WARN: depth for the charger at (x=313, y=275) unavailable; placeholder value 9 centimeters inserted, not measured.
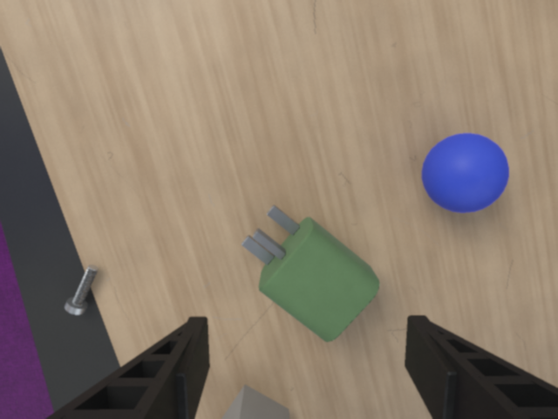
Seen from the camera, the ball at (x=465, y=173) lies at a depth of 18.1 centimeters.
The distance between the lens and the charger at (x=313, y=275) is 19.1 centimeters.
